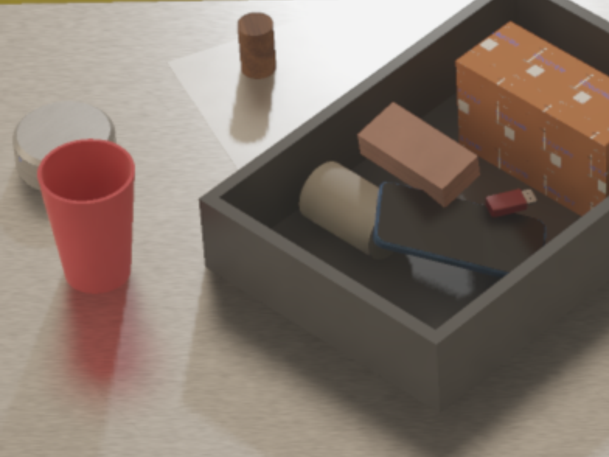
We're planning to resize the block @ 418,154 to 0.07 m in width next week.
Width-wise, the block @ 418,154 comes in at 0.05 m.
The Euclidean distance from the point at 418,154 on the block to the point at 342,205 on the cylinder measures 0.07 m.
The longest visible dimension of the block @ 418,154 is 0.1 m.
